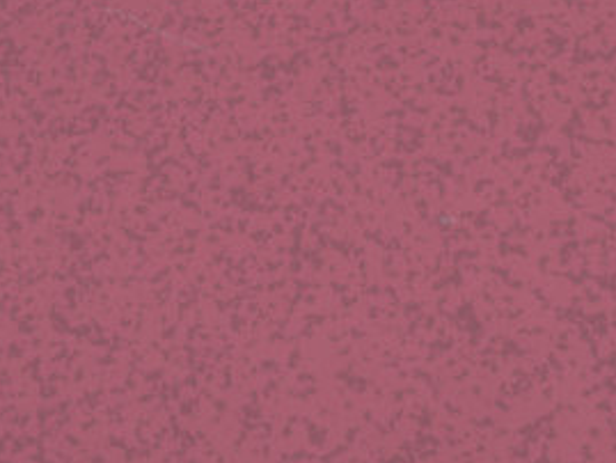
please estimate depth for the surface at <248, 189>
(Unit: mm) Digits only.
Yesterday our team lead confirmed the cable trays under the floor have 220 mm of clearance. 206
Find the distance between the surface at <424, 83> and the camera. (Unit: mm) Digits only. 207
